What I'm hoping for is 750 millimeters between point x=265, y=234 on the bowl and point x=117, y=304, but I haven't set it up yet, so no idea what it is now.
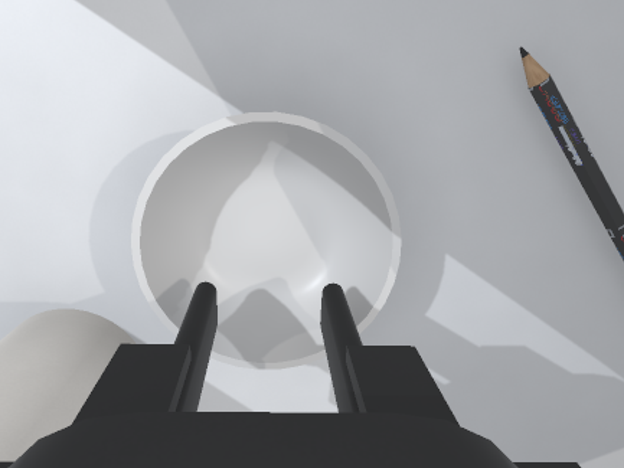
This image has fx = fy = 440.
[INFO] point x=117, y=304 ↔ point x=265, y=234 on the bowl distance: 73 millimeters
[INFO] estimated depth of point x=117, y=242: 175 millimeters
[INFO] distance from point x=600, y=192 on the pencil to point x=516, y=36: 68 millimeters
